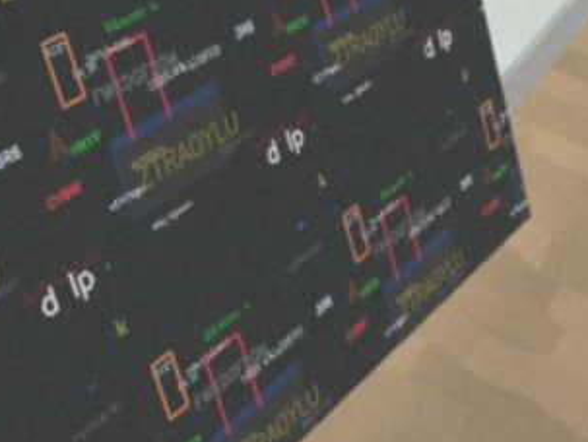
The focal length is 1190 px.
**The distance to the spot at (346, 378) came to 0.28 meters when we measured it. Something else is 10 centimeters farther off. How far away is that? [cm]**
38

